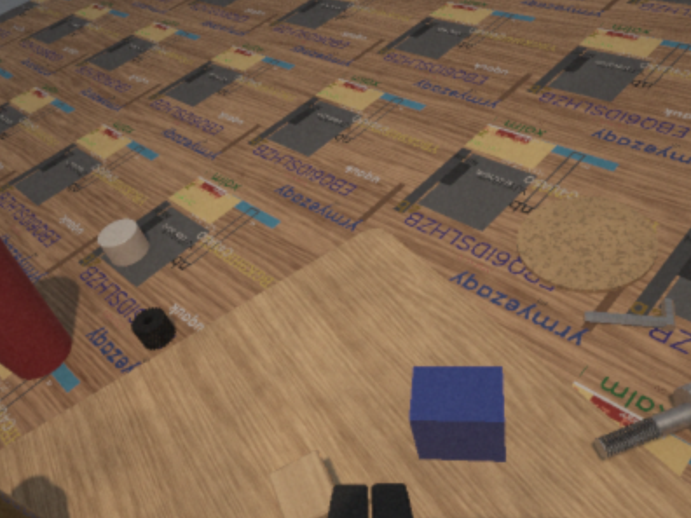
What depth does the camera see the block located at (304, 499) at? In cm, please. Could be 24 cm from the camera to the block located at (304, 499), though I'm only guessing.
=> 30
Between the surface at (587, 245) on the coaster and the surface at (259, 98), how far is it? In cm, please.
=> 42
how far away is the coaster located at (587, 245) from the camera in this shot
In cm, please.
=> 42.2
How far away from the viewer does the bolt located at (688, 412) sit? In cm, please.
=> 30.4
